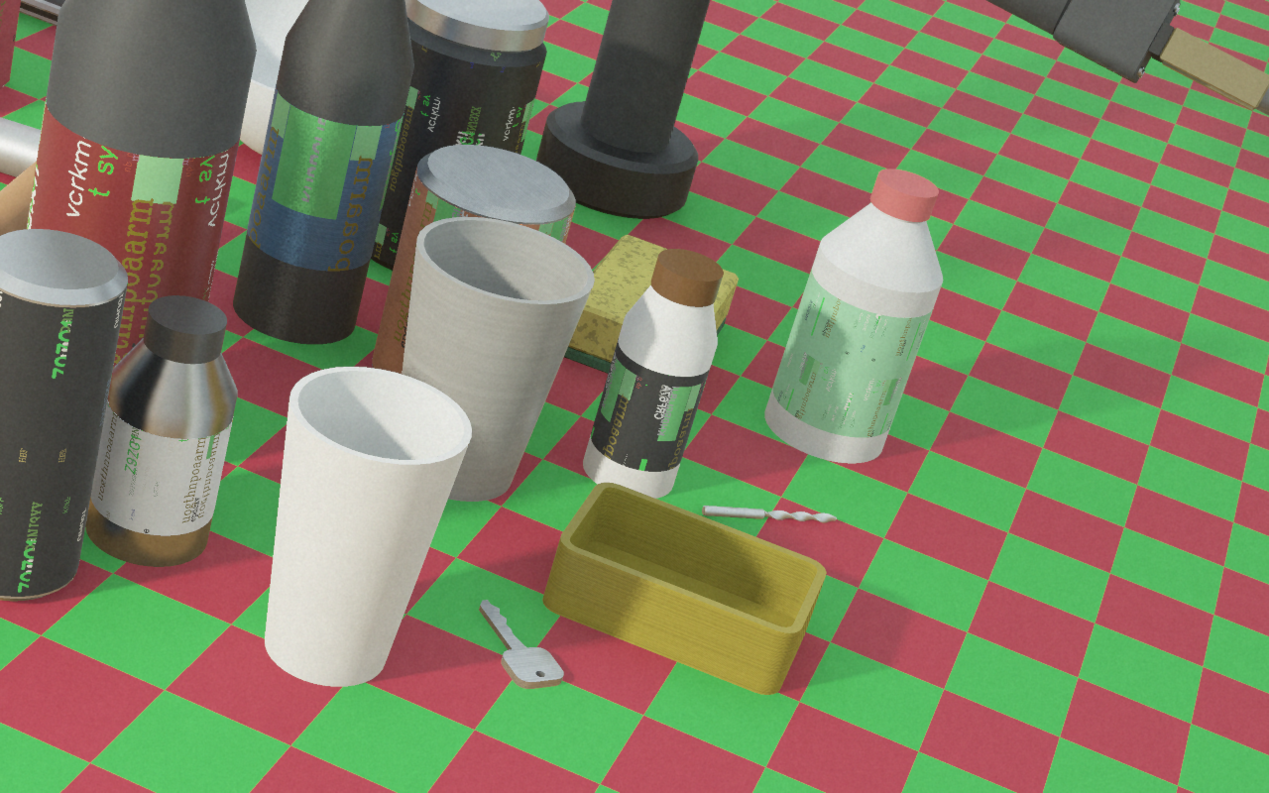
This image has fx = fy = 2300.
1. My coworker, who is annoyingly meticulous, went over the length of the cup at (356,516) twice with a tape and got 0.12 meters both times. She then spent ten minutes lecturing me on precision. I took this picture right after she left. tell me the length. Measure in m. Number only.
0.12
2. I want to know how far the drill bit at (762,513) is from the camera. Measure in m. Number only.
1.06
